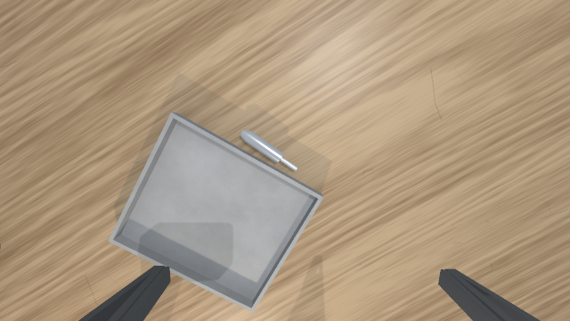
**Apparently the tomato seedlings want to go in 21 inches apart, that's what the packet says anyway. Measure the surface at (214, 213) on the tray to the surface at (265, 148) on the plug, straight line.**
Measured point to point, the surface at (214, 213) on the tray and the surface at (265, 148) on the plug are 3.2 inches apart.

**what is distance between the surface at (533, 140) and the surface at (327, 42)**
In the real scene, the surface at (533, 140) and the surface at (327, 42) are separated by 8.4 inches, point to point.

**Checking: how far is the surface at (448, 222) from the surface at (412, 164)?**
Between the surface at (448, 222) and the surface at (412, 164), the distance is 2.8 inches.

